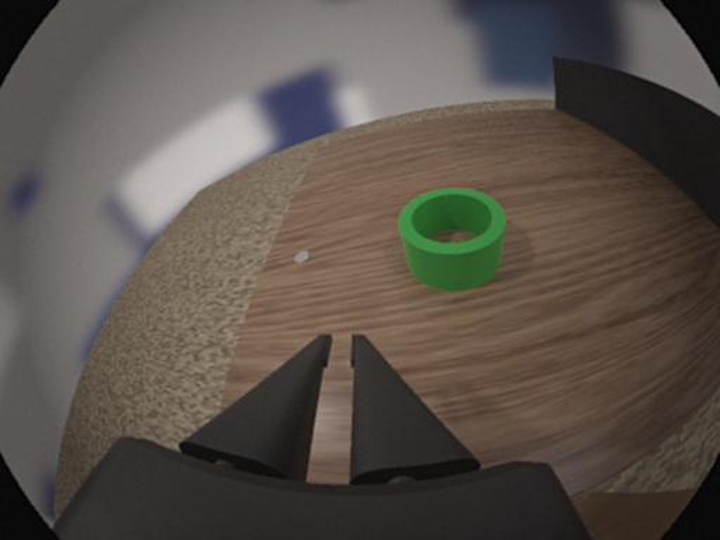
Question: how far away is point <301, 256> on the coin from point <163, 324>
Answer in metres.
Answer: ~2.249 metres.

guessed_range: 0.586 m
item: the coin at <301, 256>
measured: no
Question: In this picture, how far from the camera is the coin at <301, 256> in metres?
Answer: ~0.318 metres.

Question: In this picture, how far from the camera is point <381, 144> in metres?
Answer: ~0.539 metres.

